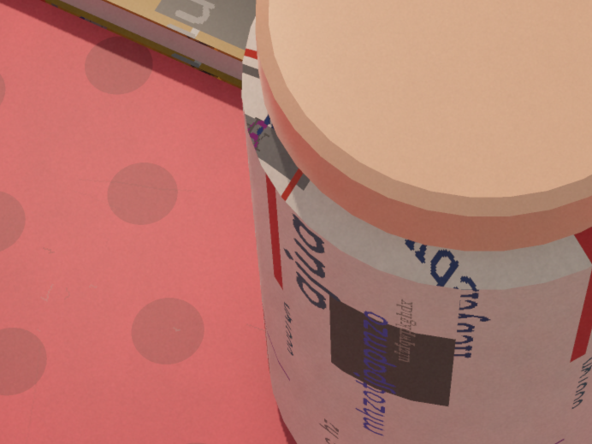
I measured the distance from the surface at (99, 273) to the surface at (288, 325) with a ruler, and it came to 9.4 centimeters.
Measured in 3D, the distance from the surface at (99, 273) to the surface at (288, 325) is 9.4 centimeters.
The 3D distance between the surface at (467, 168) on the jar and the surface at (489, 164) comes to 0.4 centimeters.
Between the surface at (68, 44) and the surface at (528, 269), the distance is 19.9 centimeters.
